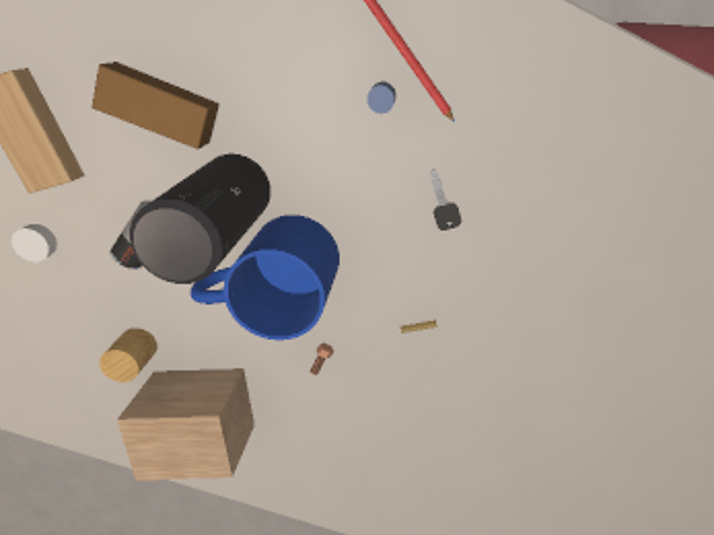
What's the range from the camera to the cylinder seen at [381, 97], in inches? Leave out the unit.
17.3

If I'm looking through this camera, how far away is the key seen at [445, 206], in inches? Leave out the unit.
19.1

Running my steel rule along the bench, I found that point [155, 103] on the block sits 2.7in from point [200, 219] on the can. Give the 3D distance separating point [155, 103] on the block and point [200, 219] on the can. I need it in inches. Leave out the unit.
2.7

